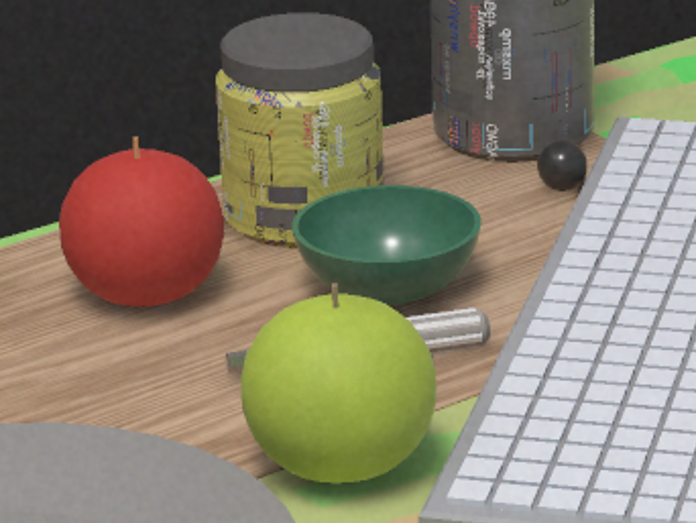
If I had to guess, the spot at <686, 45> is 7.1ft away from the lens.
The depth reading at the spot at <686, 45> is 5.6ft.
